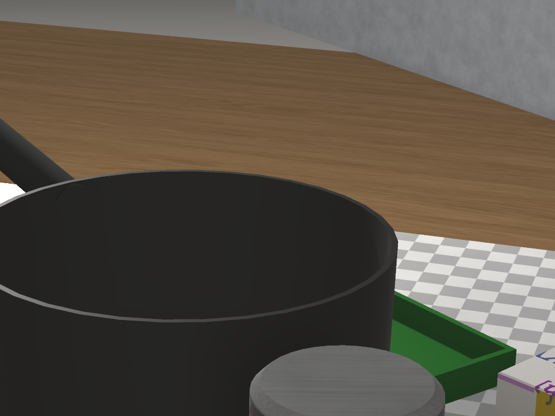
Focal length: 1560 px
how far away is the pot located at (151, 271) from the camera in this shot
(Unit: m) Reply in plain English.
Roughly 0.83 meters from the viewpoint.

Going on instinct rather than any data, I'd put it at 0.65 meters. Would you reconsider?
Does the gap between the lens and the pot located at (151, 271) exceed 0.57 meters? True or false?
True

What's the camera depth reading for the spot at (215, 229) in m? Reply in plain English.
Its depth is about 0.82 meters.

